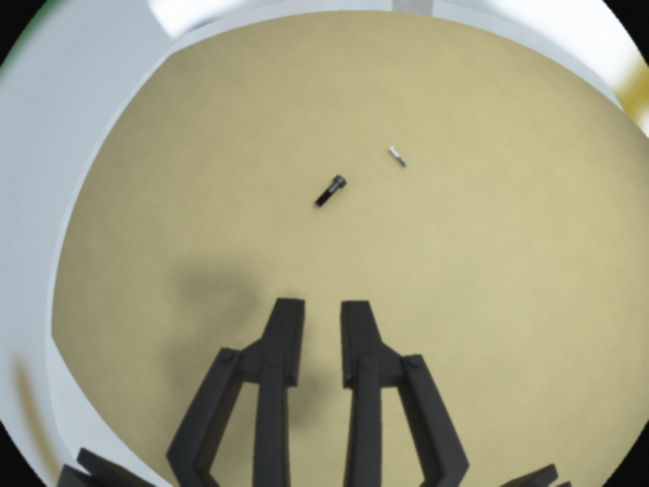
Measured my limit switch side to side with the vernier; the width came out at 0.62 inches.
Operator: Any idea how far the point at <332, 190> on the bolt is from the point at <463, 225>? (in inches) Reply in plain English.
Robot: Straight-line distance, the point at <332, 190> on the bolt to the point at <463, 225>: 5 inches.
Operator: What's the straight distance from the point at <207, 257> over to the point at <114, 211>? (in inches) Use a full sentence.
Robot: The straight-line distance between the point at <207, 257> and the point at <114, 211> is 10.5 inches.
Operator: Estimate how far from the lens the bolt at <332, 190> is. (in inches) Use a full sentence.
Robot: The distance between the lens and the bolt at <332, 190> is 8 inches.
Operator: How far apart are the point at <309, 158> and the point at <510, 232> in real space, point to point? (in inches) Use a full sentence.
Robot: From the point at <309, 158> to the point at <510, 232> it is 8.6 inches.
